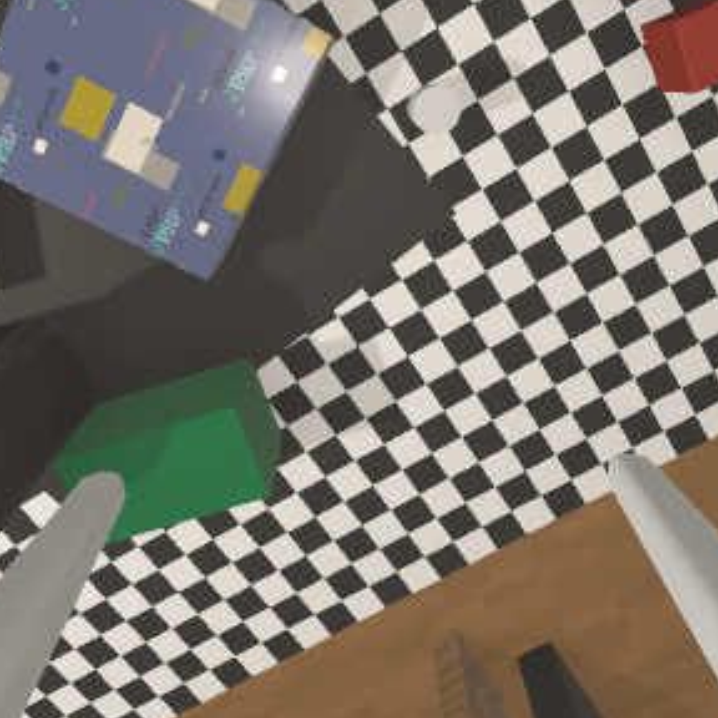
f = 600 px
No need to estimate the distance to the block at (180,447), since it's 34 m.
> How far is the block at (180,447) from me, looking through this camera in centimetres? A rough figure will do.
Roughly 34 centimetres. The 34 m figure must have the wrong number or unit.
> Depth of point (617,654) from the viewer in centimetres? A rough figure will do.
159 centimetres.
